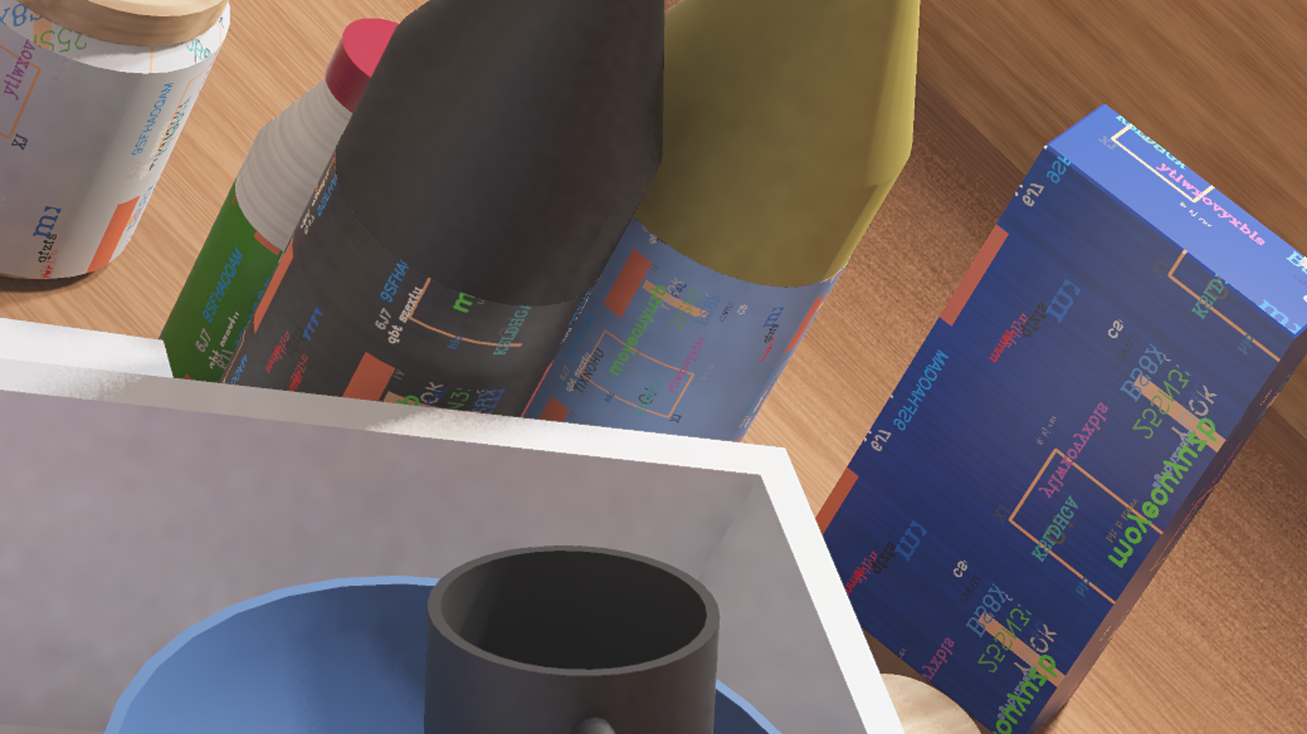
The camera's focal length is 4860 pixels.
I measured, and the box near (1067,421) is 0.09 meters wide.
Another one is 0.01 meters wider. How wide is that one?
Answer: 0.1 meters.
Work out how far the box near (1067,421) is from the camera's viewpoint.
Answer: 1.35 meters.
